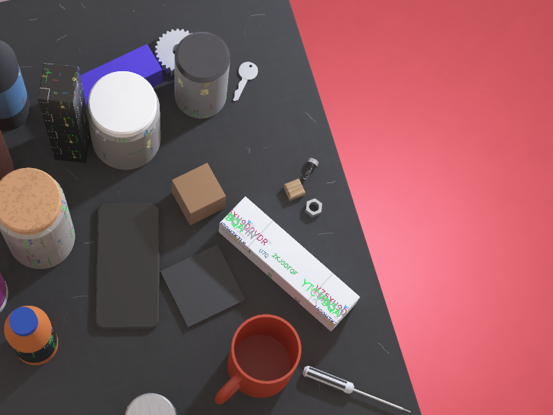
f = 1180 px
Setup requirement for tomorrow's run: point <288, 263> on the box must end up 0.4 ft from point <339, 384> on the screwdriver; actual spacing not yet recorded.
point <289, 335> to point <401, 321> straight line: 2.9 ft
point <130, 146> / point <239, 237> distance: 0.6 ft
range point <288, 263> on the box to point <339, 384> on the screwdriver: 0.5 ft
